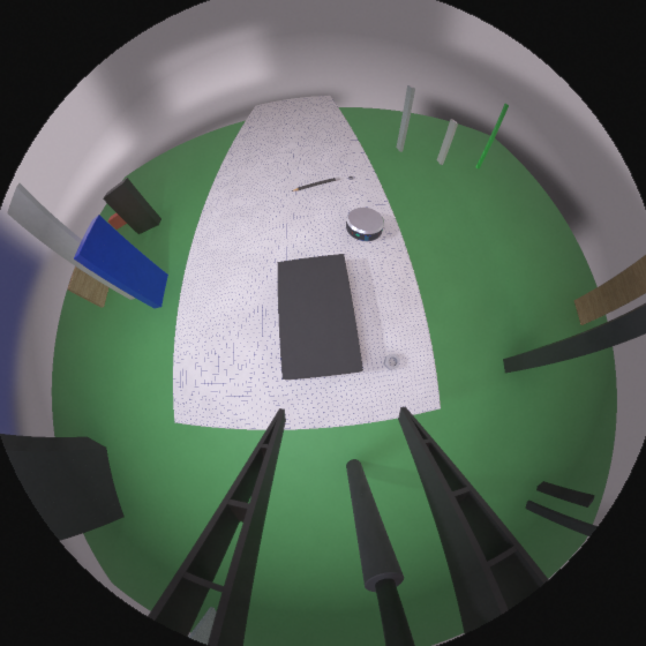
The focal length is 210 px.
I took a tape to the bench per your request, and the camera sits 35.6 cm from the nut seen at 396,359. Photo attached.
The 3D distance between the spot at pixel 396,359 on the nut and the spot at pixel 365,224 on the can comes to 28.5 cm.
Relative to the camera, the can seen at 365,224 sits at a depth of 41.8 cm.
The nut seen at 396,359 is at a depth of 35.6 cm.
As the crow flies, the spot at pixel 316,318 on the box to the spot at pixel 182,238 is 200.9 cm.
